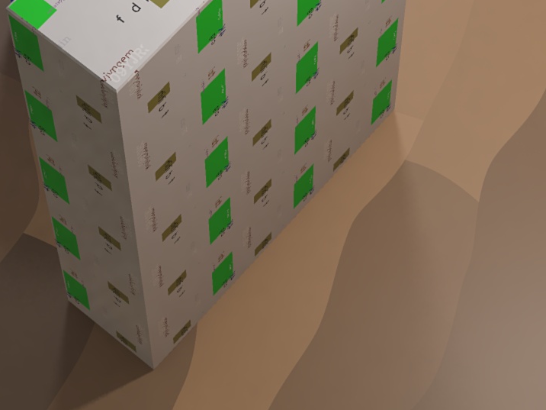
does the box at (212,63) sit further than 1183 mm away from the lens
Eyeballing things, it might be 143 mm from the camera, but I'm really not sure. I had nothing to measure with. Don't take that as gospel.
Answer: No
